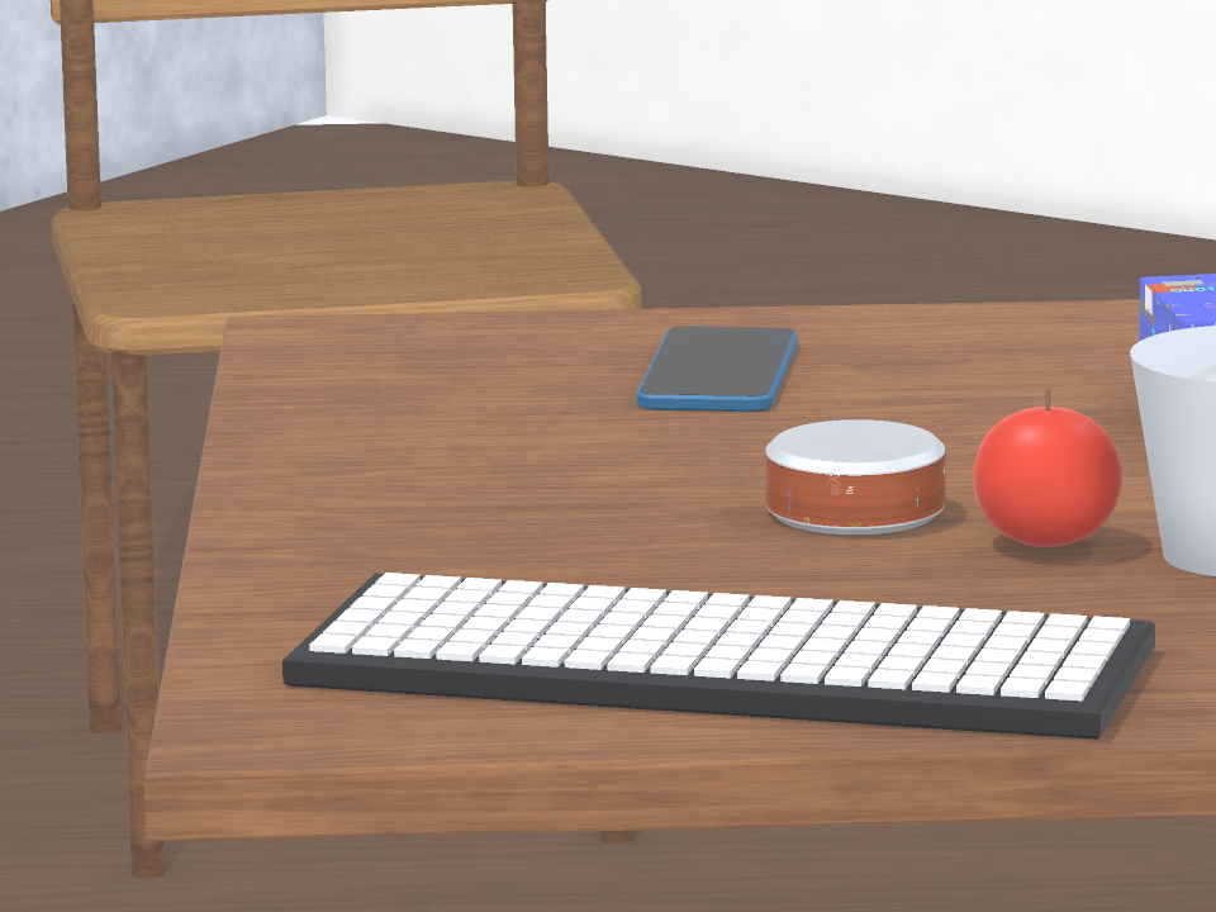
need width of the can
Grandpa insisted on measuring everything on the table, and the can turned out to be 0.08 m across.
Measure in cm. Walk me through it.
Actual span = 8.0 cm (as stated)
So the width is 8.0 cm.
